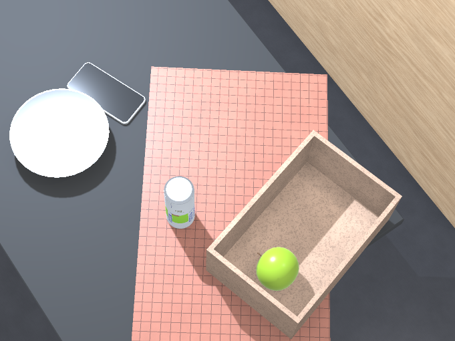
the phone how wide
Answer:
0.2 feet
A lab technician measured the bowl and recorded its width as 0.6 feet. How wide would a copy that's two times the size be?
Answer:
1.2 feet
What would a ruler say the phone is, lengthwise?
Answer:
0.5 feet
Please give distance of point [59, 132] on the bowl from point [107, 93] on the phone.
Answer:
0.4 feet
